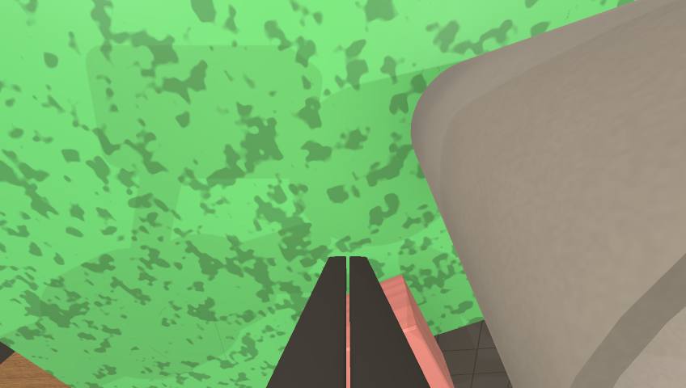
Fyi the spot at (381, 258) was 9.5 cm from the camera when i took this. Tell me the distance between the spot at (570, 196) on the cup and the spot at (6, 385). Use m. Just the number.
2.016
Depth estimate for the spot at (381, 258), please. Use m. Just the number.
0.095
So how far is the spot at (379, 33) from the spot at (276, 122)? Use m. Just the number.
0.035
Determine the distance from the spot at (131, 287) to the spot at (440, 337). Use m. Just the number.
0.123
